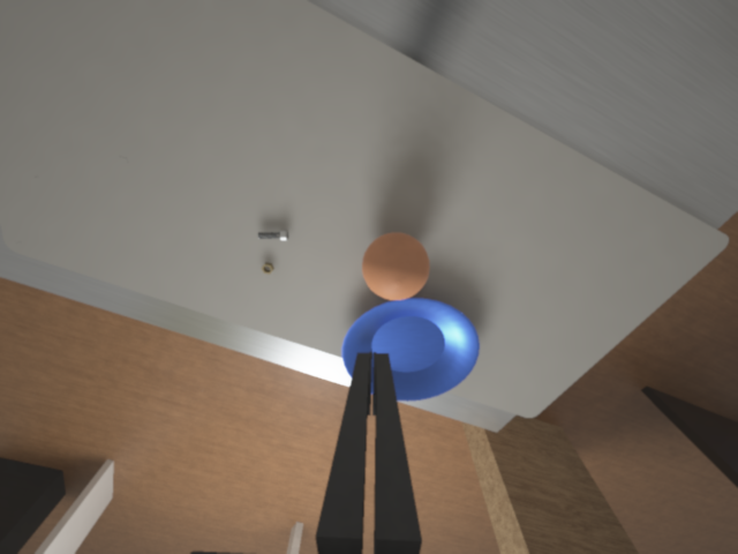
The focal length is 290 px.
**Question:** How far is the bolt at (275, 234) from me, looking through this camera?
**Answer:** 25.2 centimeters

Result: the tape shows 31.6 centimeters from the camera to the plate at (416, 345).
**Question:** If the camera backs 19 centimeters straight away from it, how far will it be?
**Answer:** 50.6 centimeters

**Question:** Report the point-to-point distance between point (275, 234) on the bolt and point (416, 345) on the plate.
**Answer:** 18.7 centimeters

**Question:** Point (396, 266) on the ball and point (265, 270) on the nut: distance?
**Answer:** 13.3 centimeters

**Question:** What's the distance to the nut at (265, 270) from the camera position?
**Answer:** 27.4 centimeters

